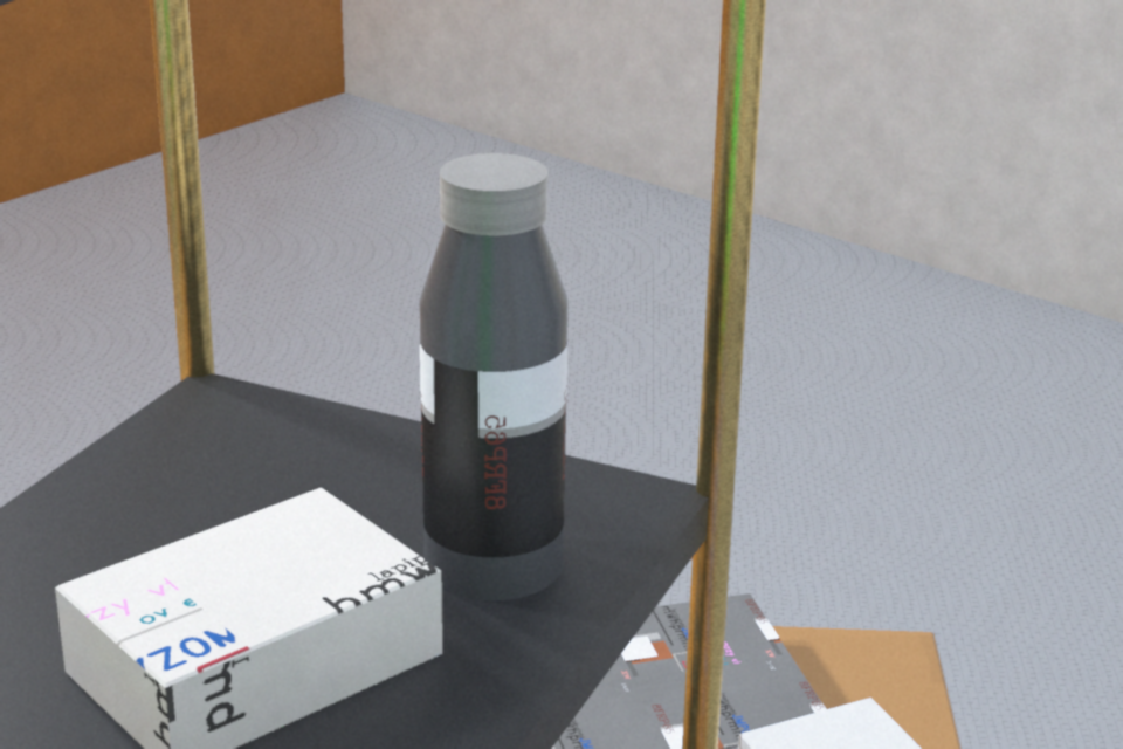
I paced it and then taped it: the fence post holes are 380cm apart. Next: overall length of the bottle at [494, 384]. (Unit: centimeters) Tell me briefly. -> Approximately 13.2cm.
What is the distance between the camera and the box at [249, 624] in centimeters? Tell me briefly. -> 49.6cm or so.
